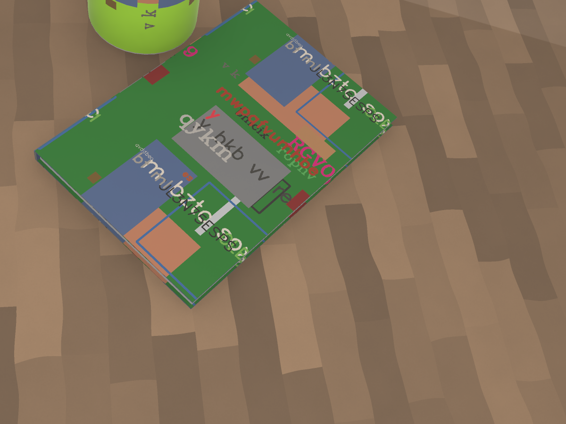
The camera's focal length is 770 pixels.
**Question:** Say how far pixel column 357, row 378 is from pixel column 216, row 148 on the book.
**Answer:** 0.165 meters

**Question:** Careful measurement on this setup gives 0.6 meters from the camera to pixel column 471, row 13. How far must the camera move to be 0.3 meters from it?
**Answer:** 0.3 meters

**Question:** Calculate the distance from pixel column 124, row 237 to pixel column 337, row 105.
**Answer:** 0.172 meters

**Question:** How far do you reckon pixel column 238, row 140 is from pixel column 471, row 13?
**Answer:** 0.235 meters

